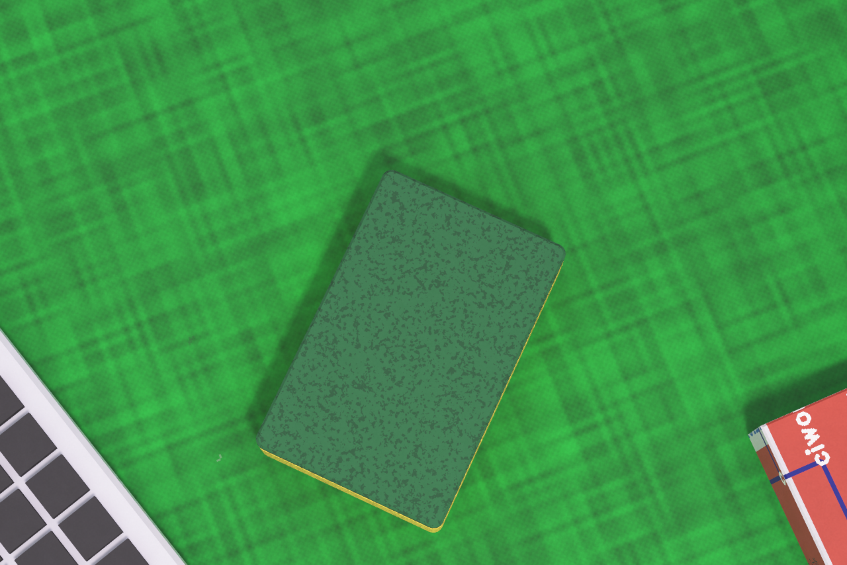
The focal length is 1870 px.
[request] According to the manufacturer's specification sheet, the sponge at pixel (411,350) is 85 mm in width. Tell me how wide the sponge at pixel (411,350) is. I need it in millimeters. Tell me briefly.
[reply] 85 mm wide.
